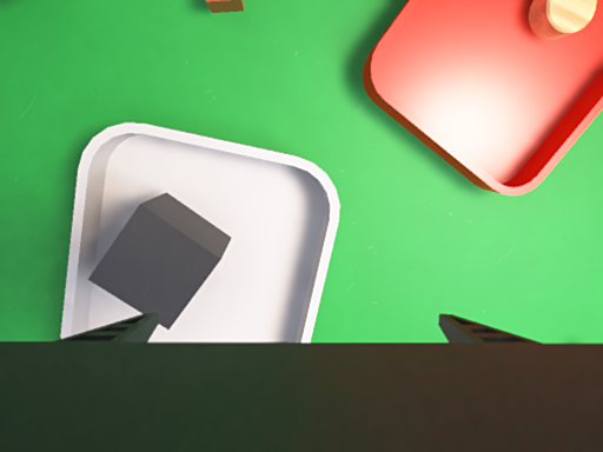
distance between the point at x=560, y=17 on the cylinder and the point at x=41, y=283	16.6 inches.
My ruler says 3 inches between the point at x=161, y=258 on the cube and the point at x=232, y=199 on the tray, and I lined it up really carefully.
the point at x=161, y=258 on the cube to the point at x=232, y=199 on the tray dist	3 inches.
